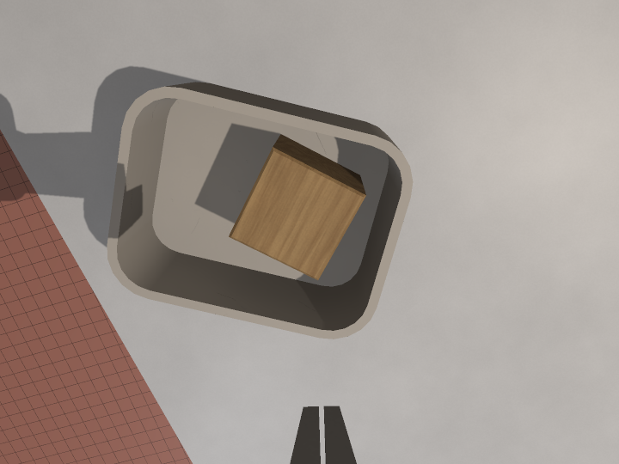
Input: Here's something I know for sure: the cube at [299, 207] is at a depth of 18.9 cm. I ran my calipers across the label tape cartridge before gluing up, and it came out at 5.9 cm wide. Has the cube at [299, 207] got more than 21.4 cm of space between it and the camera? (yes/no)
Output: no
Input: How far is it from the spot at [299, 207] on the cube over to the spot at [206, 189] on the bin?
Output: It comes to 5.6 cm.
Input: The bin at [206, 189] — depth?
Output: The camera is 22.6 cm from the bin at [206, 189].
